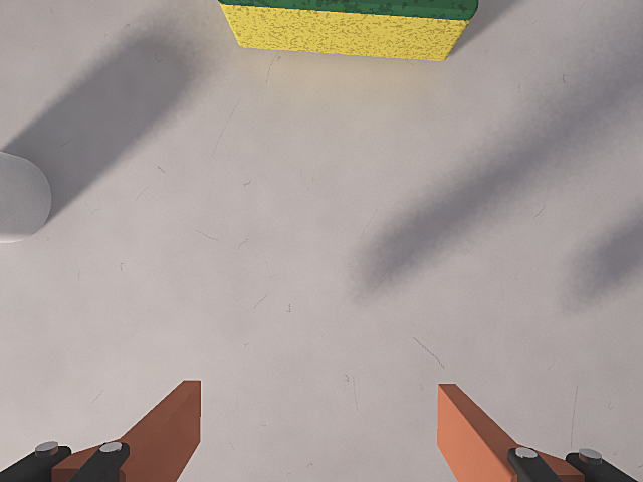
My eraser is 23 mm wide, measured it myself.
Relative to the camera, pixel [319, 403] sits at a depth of 185 mm.
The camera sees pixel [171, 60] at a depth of 187 mm.
